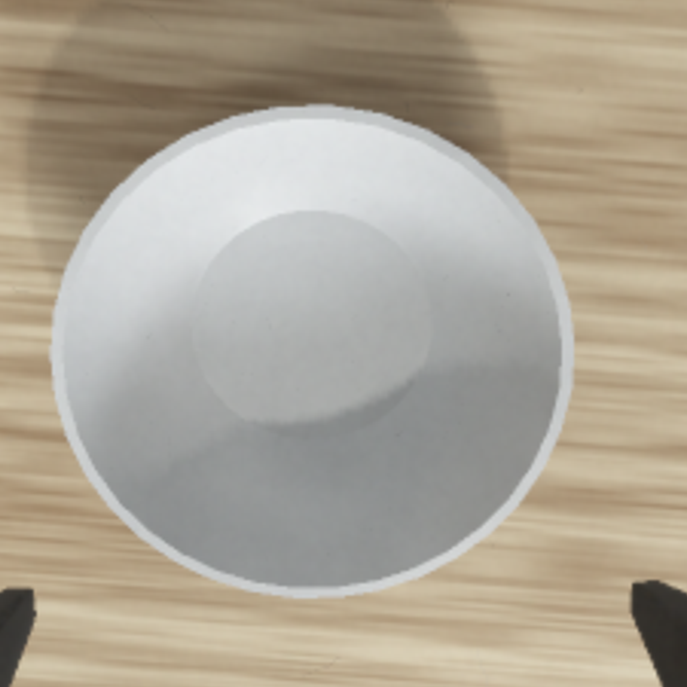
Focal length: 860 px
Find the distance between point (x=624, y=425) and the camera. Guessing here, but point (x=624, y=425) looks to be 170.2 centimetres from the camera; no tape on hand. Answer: 26.4 centimetres
